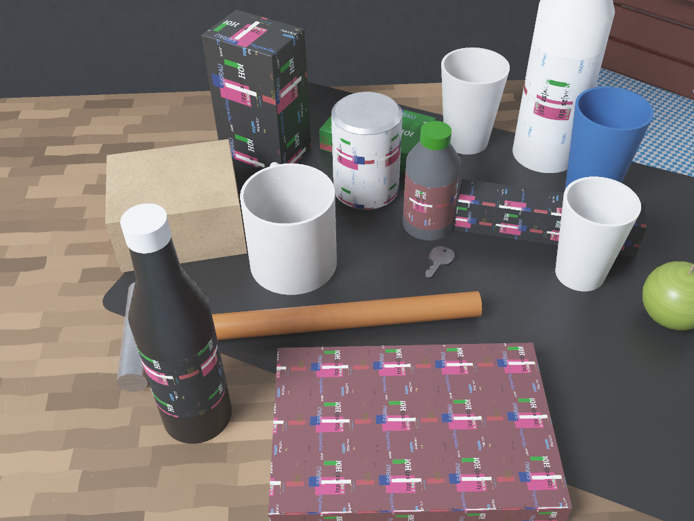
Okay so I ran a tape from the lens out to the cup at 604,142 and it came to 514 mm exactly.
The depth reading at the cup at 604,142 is 514 mm.
